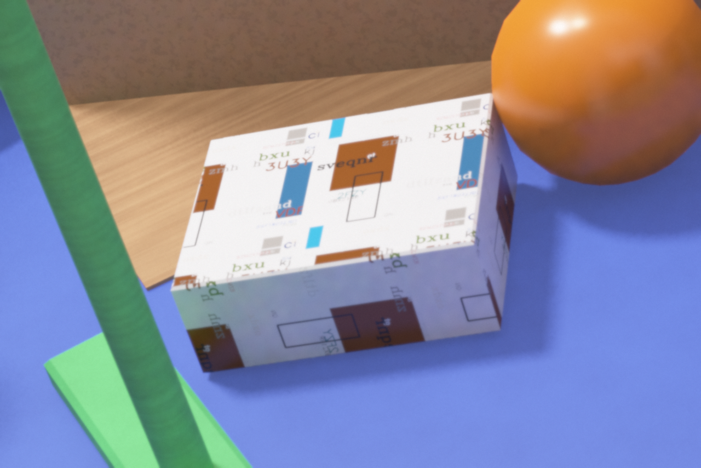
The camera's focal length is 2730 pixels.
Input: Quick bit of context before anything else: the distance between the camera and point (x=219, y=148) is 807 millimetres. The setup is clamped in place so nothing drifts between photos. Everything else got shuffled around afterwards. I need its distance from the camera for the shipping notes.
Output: 807 millimetres.
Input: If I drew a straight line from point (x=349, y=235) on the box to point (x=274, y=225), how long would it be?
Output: 26 millimetres.
